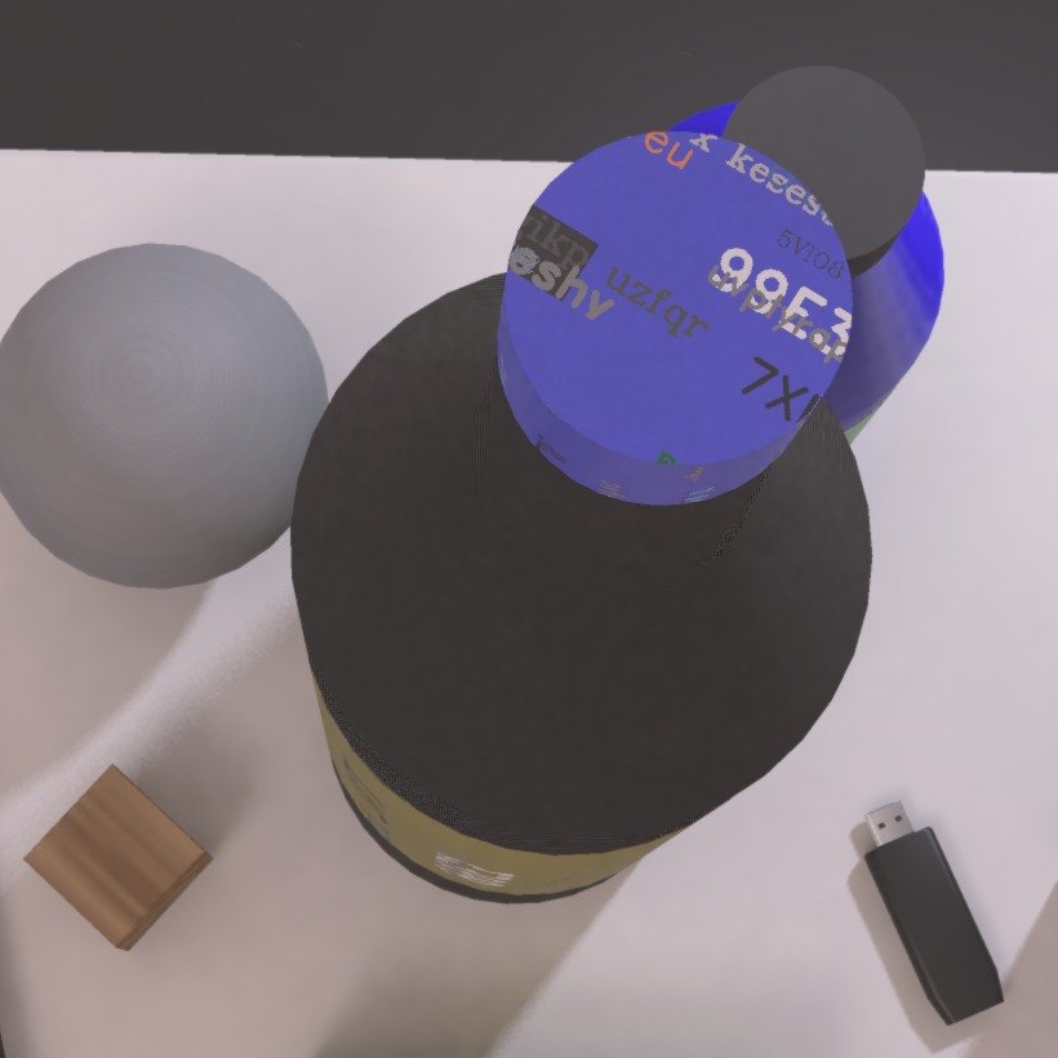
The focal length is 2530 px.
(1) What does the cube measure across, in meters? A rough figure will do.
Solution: My estimate is 0.03m.
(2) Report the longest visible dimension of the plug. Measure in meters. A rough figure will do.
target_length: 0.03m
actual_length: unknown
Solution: Around 0.04m long.
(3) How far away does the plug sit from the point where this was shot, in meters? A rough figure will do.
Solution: Roughly 0.5m from the viewpoint.
